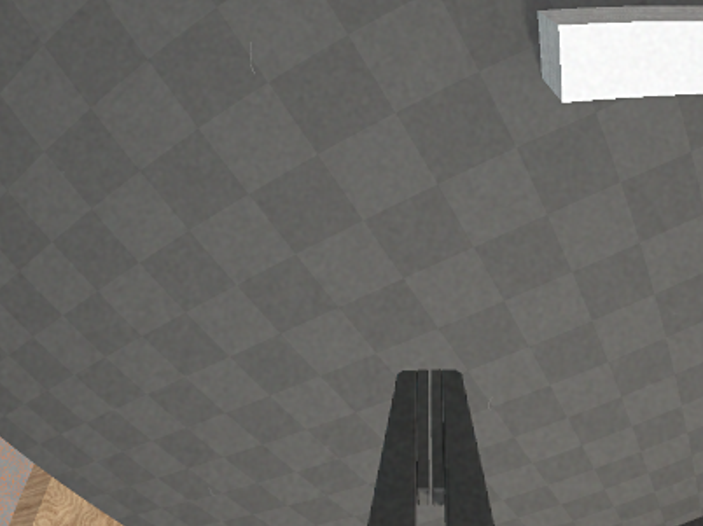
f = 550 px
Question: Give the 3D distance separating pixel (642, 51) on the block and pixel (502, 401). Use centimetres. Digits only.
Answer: 22.7

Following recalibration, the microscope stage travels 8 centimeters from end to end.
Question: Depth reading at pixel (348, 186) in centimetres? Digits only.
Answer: 24.5

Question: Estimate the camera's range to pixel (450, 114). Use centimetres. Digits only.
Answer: 22.2

